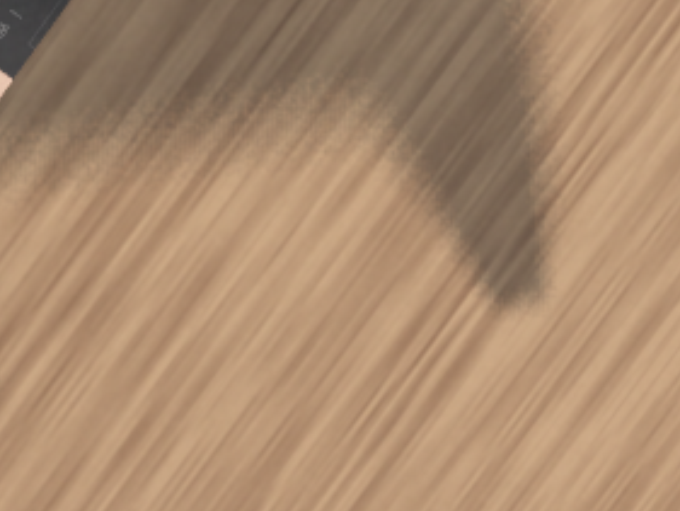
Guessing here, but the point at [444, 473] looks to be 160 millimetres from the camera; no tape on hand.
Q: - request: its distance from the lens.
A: 157 millimetres
